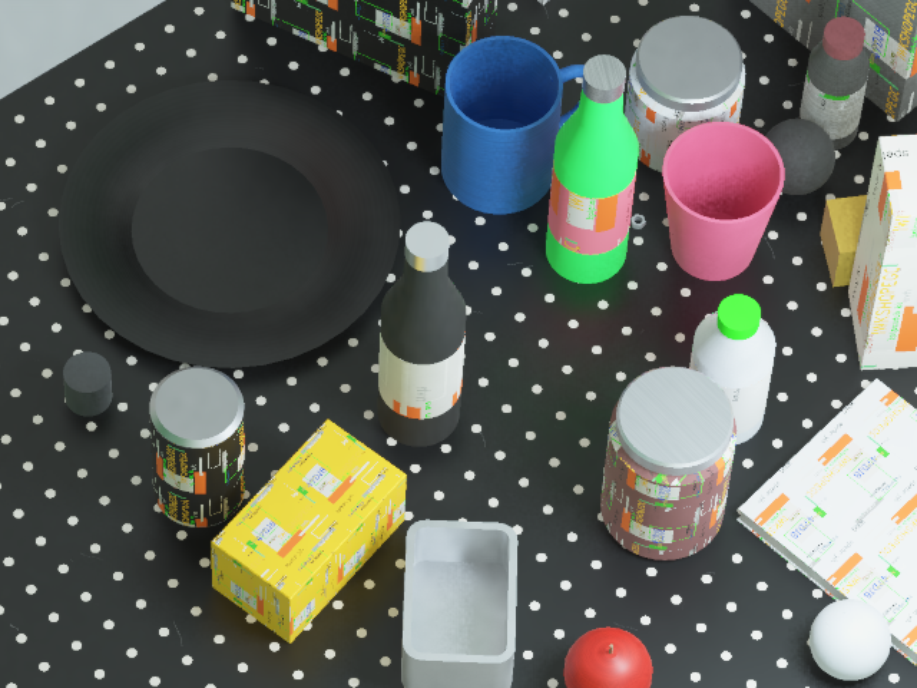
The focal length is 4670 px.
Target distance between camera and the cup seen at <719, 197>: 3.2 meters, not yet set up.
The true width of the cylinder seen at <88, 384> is 0.03 meters.
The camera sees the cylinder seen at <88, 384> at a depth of 3.36 meters.
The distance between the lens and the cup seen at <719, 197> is 3.46 meters.
